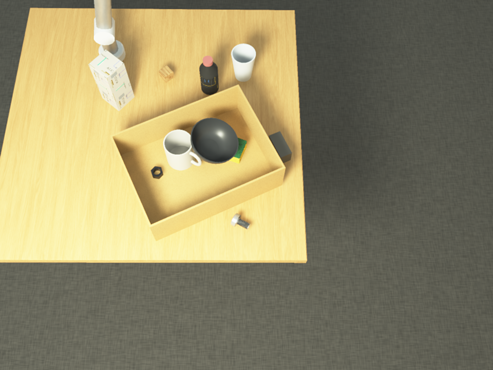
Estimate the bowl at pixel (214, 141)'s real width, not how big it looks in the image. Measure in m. 0.14 m
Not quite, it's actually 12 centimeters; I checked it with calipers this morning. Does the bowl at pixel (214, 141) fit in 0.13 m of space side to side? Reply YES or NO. YES
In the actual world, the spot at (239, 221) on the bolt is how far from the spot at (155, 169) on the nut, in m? 0.26 m
